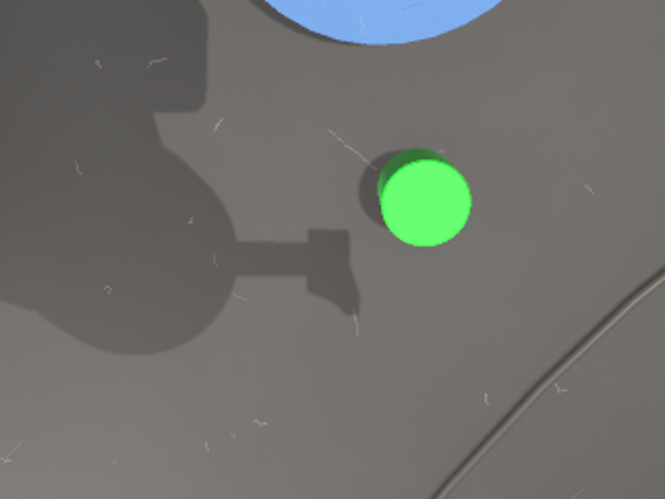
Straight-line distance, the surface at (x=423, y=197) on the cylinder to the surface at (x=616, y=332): 94 millimetres.
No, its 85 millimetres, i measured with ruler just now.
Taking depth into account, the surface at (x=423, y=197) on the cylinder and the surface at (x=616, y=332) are 85 millimetres apart.
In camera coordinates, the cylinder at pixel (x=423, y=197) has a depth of 227 millimetres.
